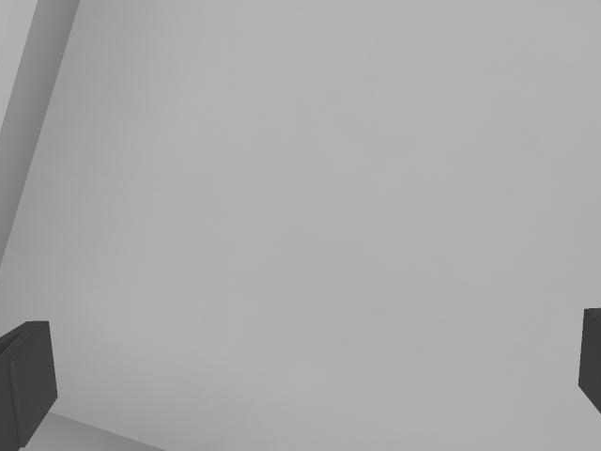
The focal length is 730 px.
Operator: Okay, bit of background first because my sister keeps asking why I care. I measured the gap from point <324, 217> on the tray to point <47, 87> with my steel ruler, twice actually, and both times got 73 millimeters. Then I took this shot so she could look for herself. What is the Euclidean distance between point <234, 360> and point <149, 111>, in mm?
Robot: approx. 68 millimeters
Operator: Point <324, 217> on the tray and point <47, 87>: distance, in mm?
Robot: 73 millimeters
